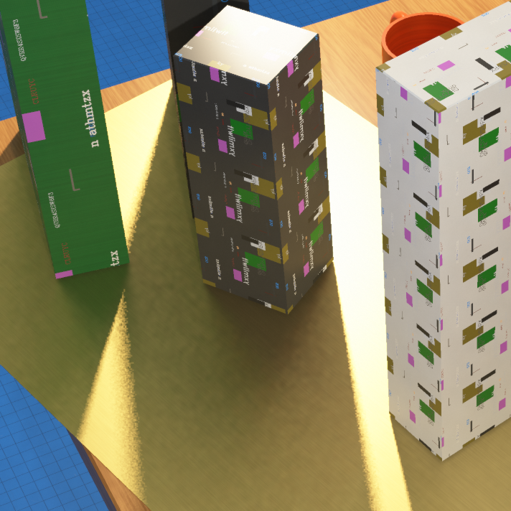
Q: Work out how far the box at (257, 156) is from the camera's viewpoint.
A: 119.4 centimeters.
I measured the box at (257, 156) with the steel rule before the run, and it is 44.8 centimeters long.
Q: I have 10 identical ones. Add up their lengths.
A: 448 centimeters.
